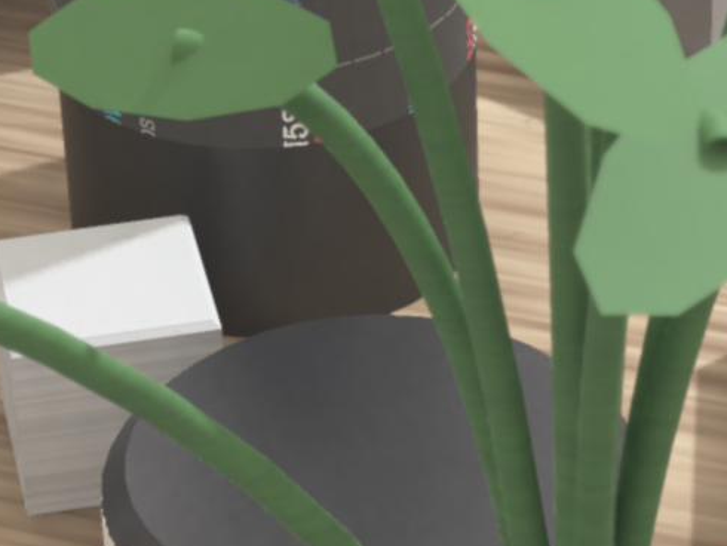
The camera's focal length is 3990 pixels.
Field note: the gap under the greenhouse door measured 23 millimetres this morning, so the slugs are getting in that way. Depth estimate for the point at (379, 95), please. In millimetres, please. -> About 690 millimetres.
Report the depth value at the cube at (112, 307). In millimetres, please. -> About 659 millimetres.
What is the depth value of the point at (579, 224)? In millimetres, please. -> About 378 millimetres.
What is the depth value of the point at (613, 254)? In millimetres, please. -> About 316 millimetres.
